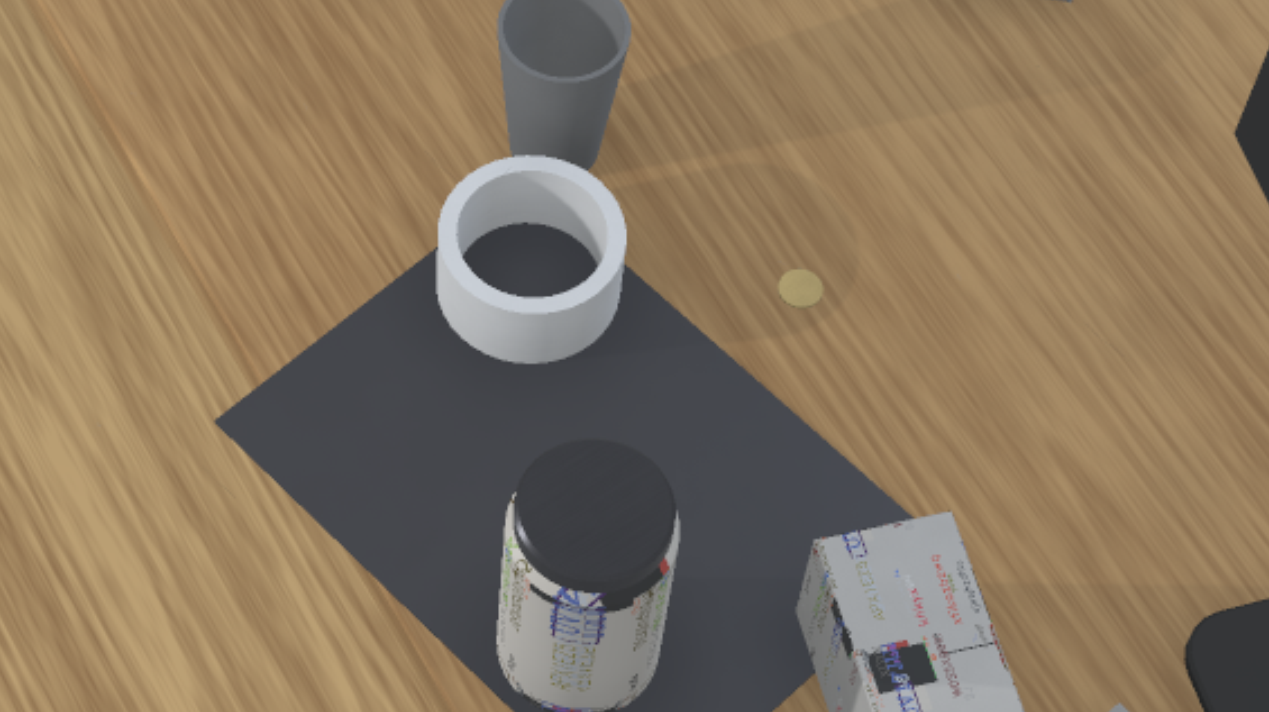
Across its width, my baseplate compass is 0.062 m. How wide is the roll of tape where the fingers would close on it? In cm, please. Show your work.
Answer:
Depth ≈ 155.5 cm
Edge pixels: (439, 255), (623, 263)
Span in pixels = √((623 - 439)² + (263 - 255)²) = 184 px
Focal length ≈ 3120 px
True span = depth · span in pixels / focal length = 155.5 · 184 / 3120 = 9.2 cm
